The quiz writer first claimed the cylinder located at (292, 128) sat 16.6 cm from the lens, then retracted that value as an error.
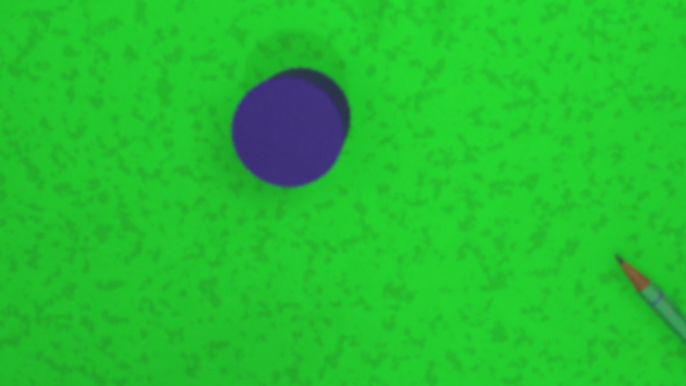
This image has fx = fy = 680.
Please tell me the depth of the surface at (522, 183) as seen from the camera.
26.1 cm

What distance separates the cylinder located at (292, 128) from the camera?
23 cm

